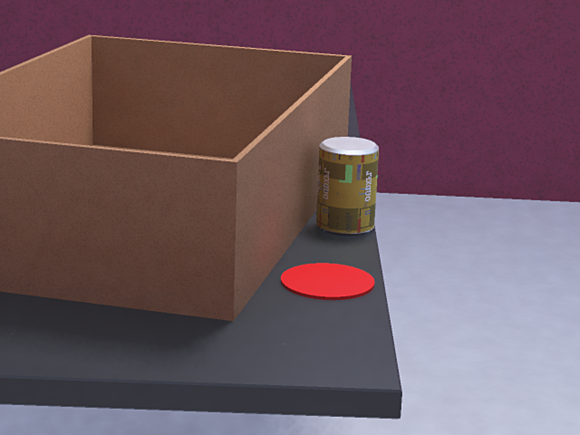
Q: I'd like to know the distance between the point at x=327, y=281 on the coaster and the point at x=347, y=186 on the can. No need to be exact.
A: 7 inches
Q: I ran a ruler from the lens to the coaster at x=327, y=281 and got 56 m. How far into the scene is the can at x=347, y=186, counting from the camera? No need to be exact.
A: 61 inches
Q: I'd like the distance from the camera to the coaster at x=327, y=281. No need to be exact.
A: About 56 inches, going by the photo. Is 56 m a typo?
